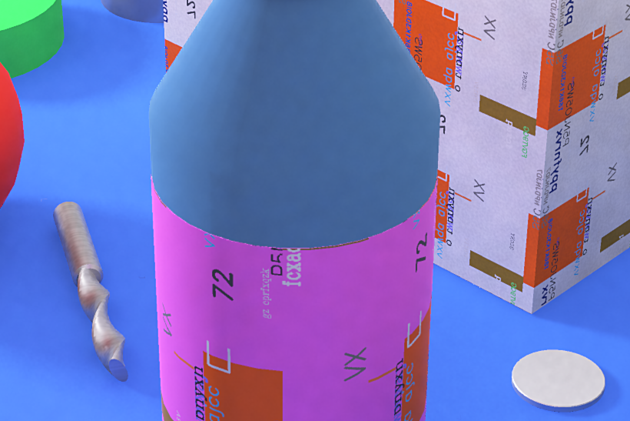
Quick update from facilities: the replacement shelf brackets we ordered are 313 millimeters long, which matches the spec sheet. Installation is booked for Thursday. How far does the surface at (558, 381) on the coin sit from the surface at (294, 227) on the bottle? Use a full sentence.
The direct distance between the surface at (294, 227) on the bottle and the surface at (558, 381) on the coin works out to 139 millimeters.
